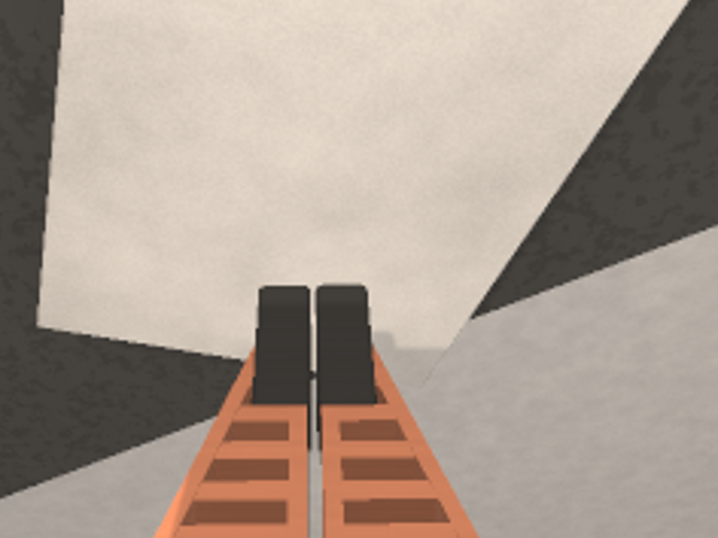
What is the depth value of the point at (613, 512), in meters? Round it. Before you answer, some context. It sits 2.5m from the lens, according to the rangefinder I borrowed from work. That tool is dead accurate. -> 2.5
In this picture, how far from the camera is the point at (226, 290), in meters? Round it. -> 0.18
